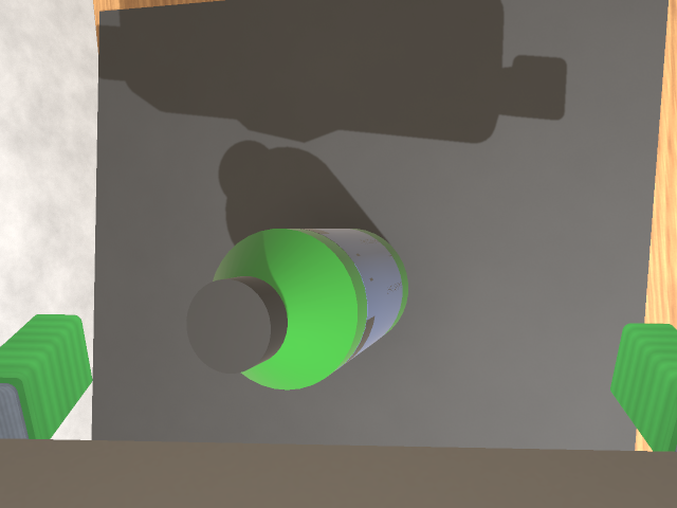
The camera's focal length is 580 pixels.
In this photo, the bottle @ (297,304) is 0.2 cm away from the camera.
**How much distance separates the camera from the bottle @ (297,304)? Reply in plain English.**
That 0.2 cm doesn't fit this picture. I'd estimate 0.2 meters.

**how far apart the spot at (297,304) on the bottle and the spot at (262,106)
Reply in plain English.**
Around 0.16 meters, point to point.

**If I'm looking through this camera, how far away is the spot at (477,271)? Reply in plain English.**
Approximately 0.29 meters.

